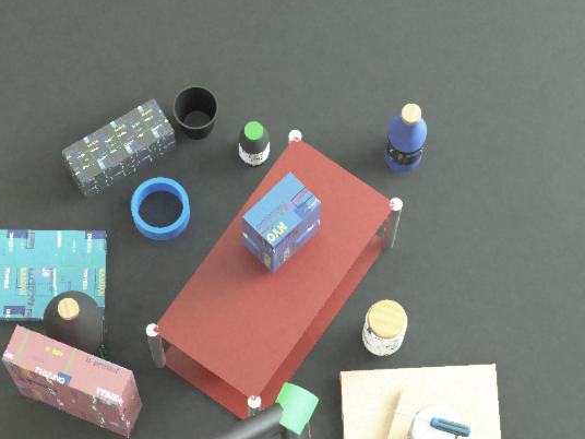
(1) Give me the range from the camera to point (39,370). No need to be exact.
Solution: 3.3 meters
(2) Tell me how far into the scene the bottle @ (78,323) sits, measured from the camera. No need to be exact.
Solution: 3.4 meters
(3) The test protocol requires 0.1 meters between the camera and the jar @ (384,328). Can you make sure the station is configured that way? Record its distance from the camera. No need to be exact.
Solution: 3.5 meters
